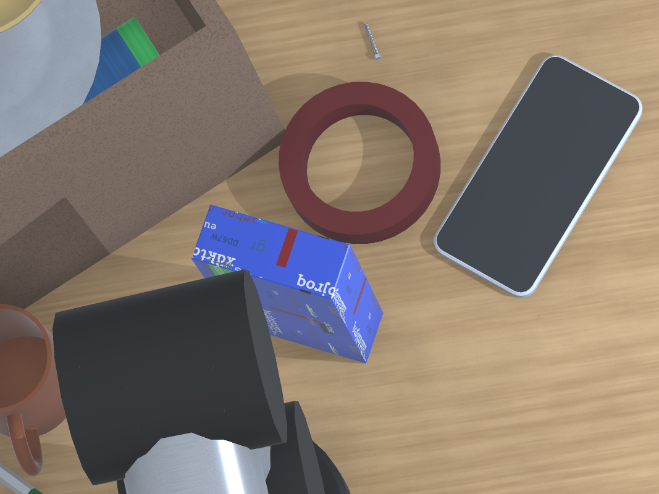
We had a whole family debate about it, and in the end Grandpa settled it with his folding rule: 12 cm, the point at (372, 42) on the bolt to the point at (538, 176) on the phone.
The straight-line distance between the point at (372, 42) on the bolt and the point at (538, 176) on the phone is 12 cm.
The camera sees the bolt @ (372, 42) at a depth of 160 cm.
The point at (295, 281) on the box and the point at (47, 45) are 22 cm apart.
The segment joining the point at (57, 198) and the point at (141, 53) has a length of 13 cm.
